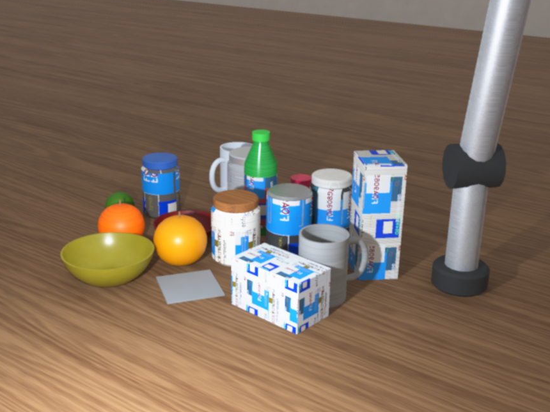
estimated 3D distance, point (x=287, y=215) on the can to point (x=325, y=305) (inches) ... 8
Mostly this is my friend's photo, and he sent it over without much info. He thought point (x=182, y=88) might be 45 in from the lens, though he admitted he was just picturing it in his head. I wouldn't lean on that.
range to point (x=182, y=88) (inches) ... 95
